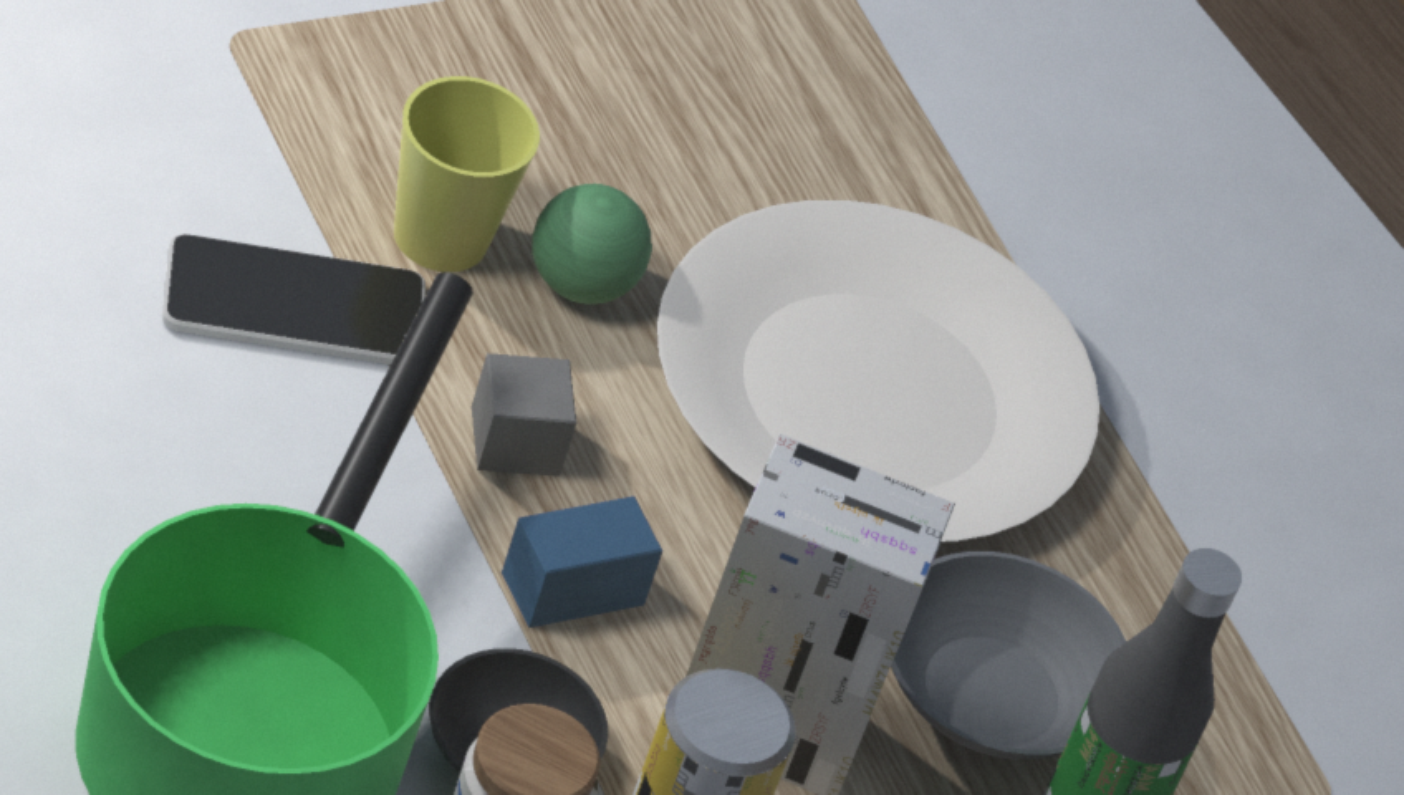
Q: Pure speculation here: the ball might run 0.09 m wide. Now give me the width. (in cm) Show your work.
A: Distance from the camera ≈ 280.7 cm
Endpoints: (550, 201), (634, 285)
Apparent span = √((634 − 550)² + (285 − 201)²) = 119 px
Focal length ≈ 5100 px
Physical span = distance from the camera × apparent span / focal length = 280.7 × 119 / 5100 = 6.5 cm
